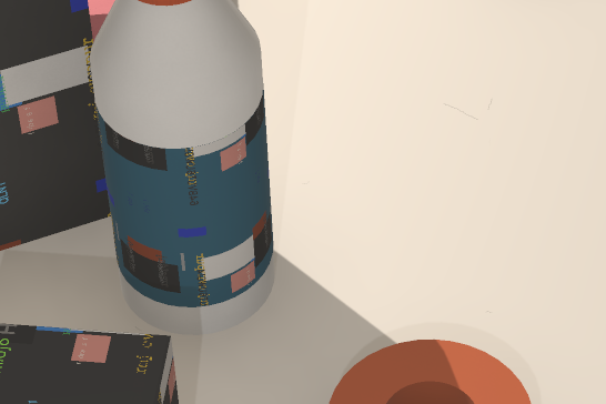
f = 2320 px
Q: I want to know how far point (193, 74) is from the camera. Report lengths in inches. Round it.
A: The camera is separated from point (193, 74) by 29 inches.
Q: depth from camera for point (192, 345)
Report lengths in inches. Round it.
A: The camera is separated from point (192, 345) by 32 inches.
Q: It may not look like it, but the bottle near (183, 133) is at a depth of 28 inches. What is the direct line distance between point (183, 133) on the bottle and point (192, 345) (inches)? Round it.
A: A string stretched from point (183, 133) on the bottle to point (192, 345) would measure 4 inches.
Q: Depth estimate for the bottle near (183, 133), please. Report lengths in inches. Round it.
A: The z-distance from the camera to the bottle near (183, 133) is 28 inches.
